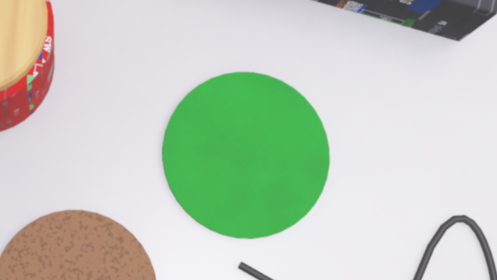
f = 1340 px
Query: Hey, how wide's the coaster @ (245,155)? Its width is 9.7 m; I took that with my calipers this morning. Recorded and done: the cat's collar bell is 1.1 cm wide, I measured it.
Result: 9.7 m can't be right. It looks like about 9.7 cm.
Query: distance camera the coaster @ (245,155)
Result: 78.4 cm
